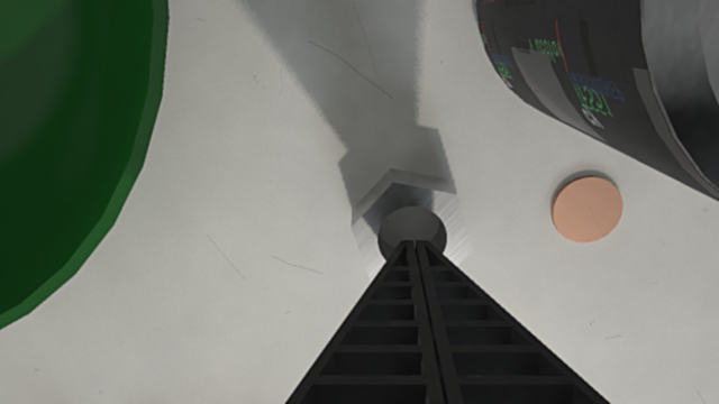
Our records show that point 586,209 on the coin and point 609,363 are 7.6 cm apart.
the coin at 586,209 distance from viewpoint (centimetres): 23.4
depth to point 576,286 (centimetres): 24.7
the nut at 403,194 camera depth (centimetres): 21.2
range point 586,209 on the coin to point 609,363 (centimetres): 7.6
